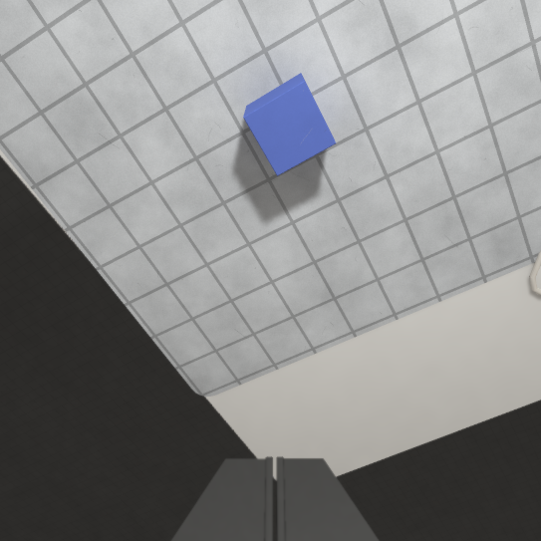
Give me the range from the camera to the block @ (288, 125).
313 mm
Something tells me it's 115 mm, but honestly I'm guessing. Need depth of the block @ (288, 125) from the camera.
313 mm
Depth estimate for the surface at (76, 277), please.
1453 mm
